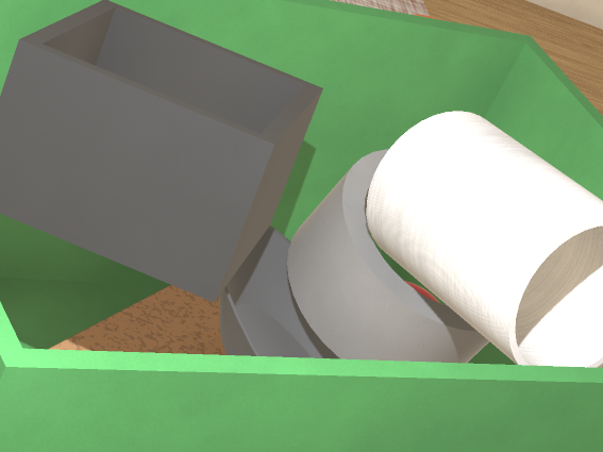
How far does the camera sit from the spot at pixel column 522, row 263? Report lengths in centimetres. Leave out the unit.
69.4

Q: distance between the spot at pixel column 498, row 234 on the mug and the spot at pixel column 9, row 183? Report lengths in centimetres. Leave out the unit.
18.7

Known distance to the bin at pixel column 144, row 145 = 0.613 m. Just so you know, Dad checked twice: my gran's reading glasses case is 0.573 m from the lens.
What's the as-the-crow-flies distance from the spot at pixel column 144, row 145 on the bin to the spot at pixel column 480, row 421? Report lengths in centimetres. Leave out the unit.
14.4

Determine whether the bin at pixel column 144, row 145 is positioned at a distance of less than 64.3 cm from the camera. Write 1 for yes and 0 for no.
1

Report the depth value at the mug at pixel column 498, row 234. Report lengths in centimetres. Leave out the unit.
65.8

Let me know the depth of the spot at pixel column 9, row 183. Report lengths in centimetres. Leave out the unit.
62.4

